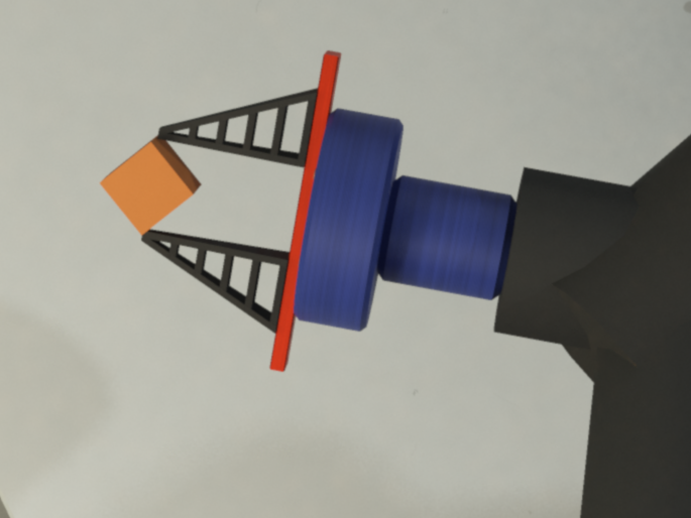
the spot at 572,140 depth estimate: 134.8 cm
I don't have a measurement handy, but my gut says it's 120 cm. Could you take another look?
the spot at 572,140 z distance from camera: 134.8 cm
